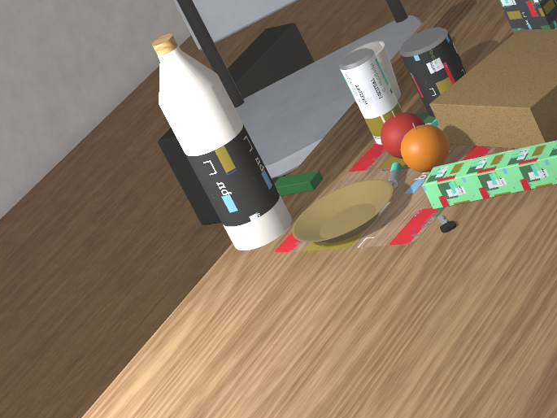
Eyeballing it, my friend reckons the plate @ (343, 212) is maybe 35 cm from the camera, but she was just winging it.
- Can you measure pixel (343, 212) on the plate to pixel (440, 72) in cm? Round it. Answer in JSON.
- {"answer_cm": 26}
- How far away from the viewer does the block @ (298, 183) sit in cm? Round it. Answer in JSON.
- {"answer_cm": 302}
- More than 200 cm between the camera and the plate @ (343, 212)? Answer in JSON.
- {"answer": true}
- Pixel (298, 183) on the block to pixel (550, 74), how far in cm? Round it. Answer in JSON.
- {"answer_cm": 41}
